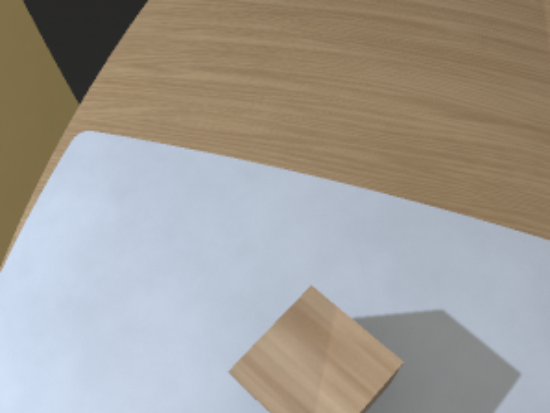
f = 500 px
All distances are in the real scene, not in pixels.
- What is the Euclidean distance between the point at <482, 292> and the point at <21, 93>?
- 67 centimeters.
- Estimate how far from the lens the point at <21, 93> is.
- 65.6 centimeters.
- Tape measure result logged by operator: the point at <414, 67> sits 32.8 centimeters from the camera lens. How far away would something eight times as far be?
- 262.4 centimeters.
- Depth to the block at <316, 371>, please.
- 18.2 centimeters.
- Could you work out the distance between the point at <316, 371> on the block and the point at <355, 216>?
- 11 centimeters.
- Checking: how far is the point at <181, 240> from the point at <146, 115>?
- 10.3 centimeters.
